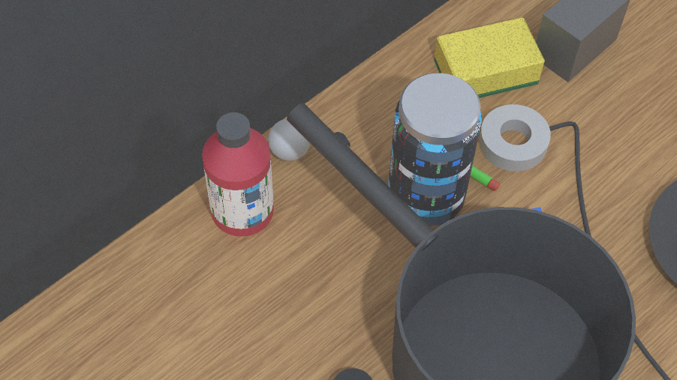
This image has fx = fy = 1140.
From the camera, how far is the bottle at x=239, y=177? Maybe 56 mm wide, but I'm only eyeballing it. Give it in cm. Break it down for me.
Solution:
Physical size ~ 6.0 cm
Opposite edges: (206, 177), (271, 170)
Size in the image = sqrt((271 - 206)**2 + (177 - 170)**2) = 65 px
Depth = focal length * physical size / size in the image = 1140 * 6.0 / 65 = 105.2 cm
